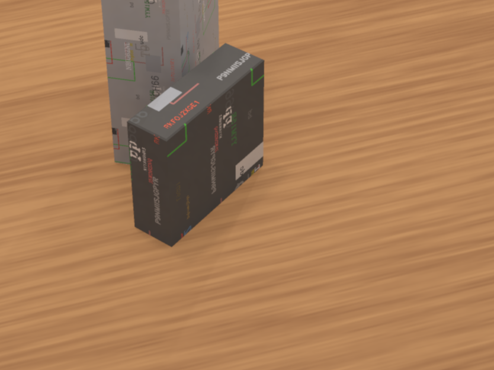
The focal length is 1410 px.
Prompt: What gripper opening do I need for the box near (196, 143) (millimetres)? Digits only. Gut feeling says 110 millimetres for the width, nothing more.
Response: 96

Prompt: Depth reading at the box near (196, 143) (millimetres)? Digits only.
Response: 741

